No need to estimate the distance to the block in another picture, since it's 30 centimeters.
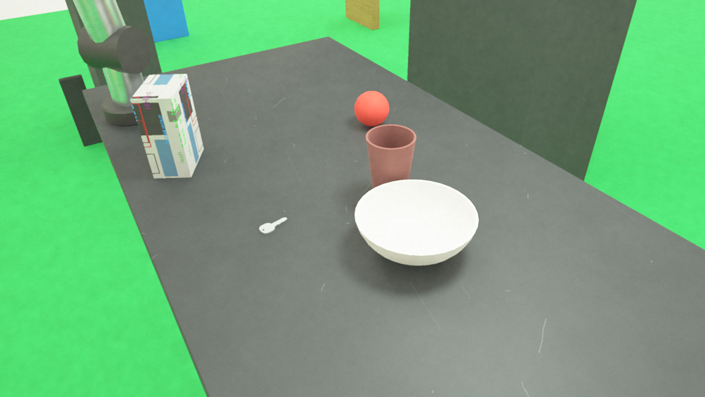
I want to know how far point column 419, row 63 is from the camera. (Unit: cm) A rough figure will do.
210 centimeters
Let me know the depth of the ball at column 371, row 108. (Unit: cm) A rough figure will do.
101 centimeters
